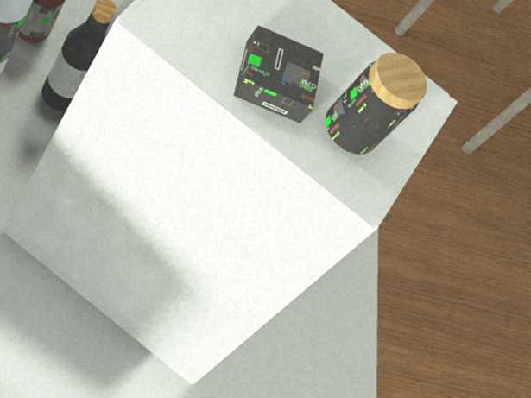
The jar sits 111.4 cm from the camera.
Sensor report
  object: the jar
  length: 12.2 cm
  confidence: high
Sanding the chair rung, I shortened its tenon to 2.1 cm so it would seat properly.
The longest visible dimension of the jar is 12.2 cm.
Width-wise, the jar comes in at 6.4 cm.
